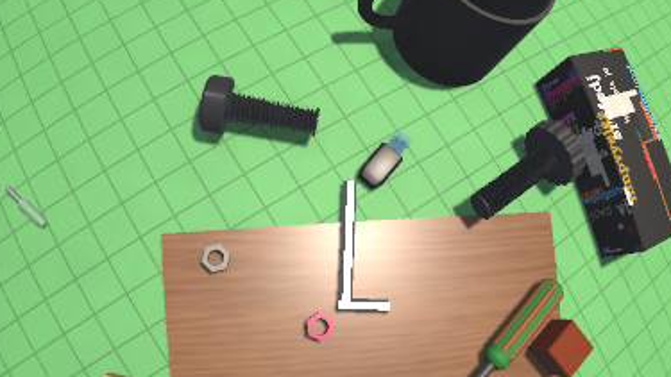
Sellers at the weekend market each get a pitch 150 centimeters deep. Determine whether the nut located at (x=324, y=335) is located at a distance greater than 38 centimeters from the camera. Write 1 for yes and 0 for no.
0
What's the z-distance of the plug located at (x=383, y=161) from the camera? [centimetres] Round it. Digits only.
33
